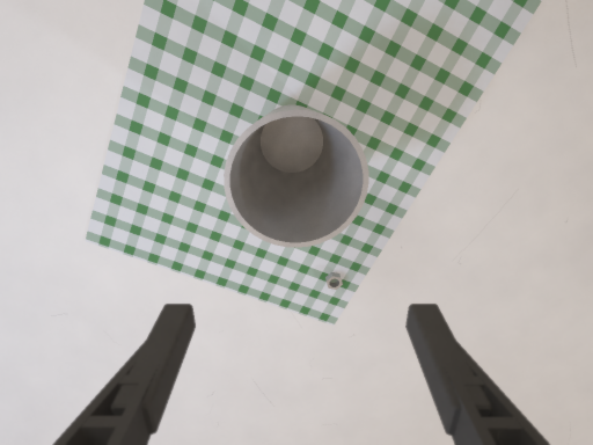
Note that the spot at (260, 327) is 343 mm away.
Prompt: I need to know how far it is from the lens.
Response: 343 mm.

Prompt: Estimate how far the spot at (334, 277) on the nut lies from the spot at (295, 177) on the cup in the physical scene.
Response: 98 mm.

